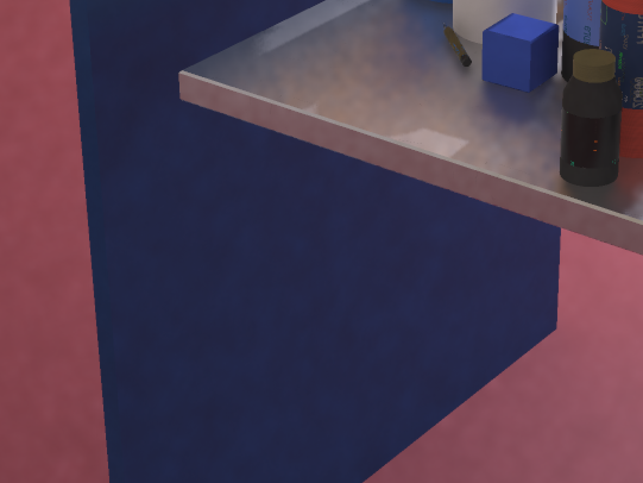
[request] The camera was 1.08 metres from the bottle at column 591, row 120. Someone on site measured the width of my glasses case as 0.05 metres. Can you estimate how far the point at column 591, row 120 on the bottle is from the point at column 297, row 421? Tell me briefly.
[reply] 0.6 metres
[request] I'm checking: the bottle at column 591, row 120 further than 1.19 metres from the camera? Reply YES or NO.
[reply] NO
